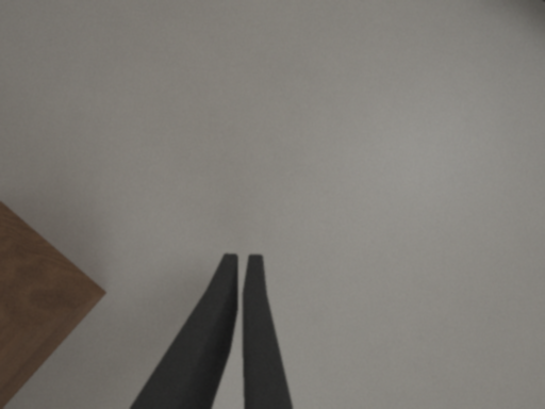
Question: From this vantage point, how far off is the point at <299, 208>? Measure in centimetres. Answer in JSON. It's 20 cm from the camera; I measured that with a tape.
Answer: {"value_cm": 20}

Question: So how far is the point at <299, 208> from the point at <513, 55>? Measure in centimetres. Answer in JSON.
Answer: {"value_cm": 16}

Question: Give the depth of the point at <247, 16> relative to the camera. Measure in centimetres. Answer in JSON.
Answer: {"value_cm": 20}

